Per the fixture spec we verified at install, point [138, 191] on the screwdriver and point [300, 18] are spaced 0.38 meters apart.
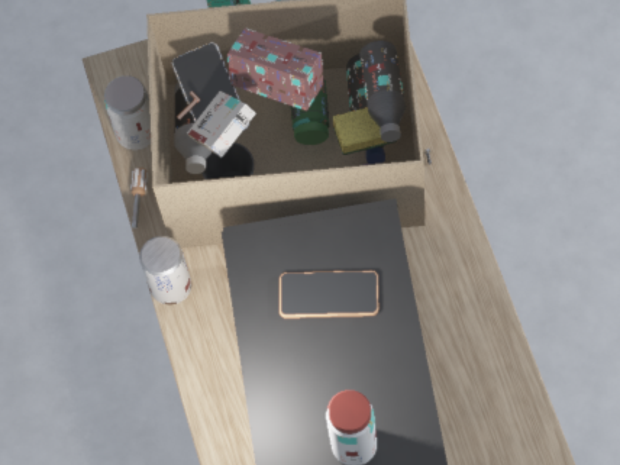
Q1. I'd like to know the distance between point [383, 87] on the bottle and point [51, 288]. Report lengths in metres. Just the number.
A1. 1.36

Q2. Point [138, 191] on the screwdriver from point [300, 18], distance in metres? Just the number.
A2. 0.38

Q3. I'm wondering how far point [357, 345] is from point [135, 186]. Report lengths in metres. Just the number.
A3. 0.51

